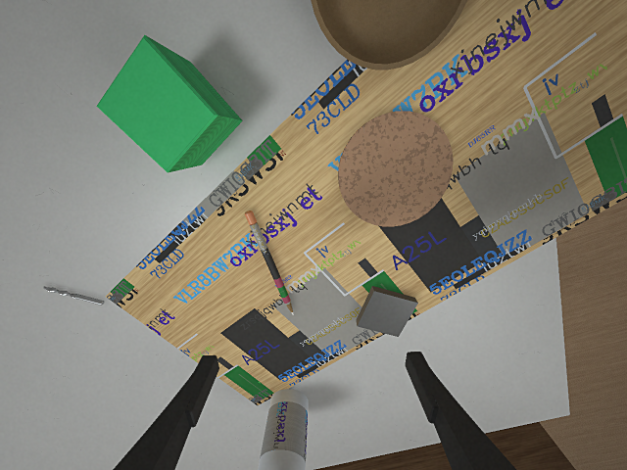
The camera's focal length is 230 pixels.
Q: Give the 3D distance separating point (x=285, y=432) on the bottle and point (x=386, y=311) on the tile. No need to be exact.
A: Somewhere around 17 cm.
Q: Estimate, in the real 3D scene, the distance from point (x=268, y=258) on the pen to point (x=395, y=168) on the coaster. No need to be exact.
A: I get 13 cm.
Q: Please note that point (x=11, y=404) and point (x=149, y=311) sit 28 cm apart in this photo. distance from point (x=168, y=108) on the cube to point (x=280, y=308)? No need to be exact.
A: 19 cm
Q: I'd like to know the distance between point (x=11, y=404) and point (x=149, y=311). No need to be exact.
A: The answer is 28 cm.
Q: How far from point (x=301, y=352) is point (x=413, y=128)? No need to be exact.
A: Straight line: 24 cm.
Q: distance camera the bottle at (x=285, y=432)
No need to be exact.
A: 24 cm from the camera.
